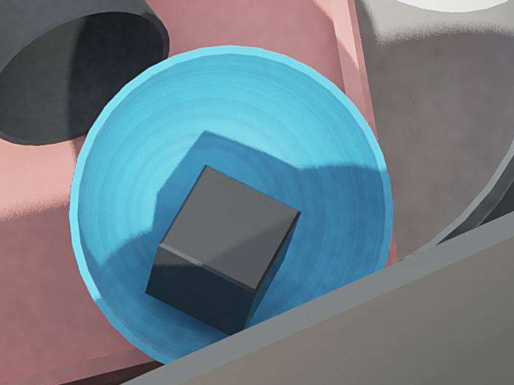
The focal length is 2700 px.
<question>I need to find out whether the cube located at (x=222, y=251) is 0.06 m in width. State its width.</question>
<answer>About 0.045 m across.</answer>
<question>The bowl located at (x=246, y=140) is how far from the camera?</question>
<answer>Roughly 1.072 m.</answer>
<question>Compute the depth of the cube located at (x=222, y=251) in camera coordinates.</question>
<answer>1.015 m, roughly.</answer>
